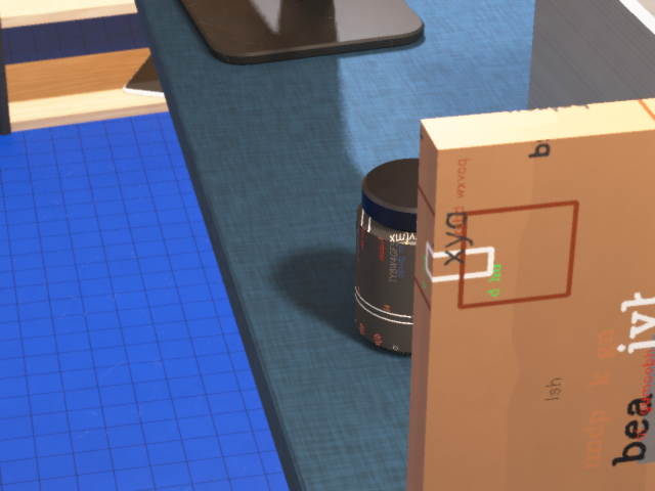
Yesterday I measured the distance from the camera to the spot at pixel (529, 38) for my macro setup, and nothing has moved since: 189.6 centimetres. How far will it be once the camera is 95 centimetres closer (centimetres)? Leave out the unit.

94.6

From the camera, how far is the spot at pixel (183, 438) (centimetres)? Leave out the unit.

275.4

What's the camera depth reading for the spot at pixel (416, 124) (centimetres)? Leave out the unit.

171.9

